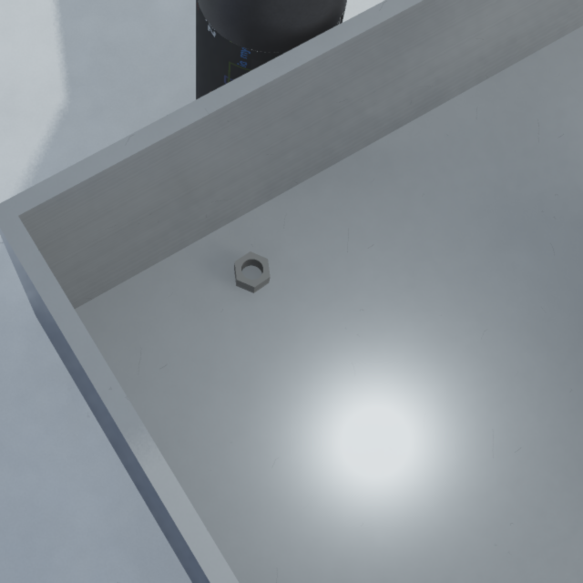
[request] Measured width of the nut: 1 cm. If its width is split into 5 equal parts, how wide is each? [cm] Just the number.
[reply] 0.2
